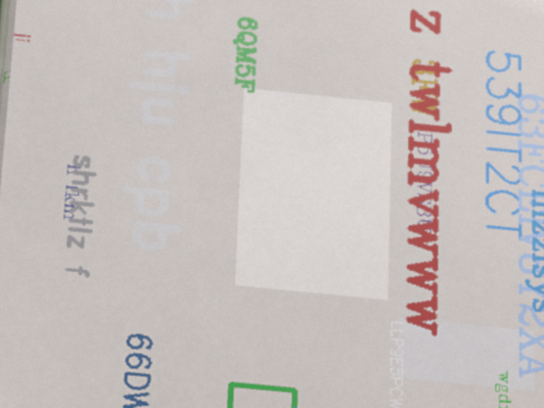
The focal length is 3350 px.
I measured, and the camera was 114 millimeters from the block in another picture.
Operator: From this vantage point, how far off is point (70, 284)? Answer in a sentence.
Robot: That's 410 millimeters.
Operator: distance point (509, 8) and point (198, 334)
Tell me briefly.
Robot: 65 millimeters
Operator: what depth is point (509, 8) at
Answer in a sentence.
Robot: Its depth is about 439 millimeters.
